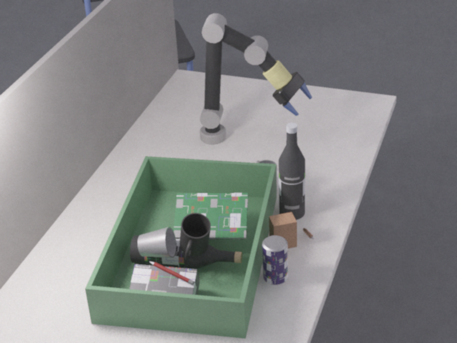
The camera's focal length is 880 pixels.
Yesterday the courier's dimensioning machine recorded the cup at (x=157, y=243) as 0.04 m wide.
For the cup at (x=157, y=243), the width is 0.04 m.
